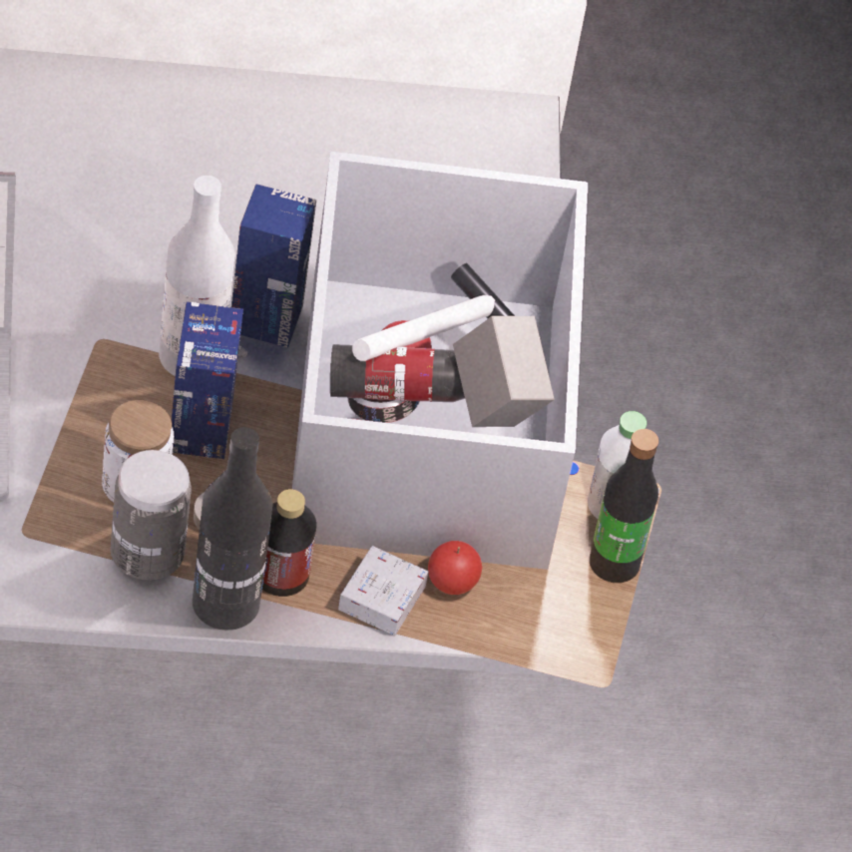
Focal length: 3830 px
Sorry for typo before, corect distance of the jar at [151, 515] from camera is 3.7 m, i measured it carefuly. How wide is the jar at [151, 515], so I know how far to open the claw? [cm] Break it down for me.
Depth ~ 370.0 cm (your figure)
Edges: (112, 512), (188, 517)
Size in pixels = sqrt((188 - 112)**2 + (517 - 512)**2) = 76 px
Real size = depth * size in pixels / focal length = 370.0 * 76 / 3830 = 7.3 cm
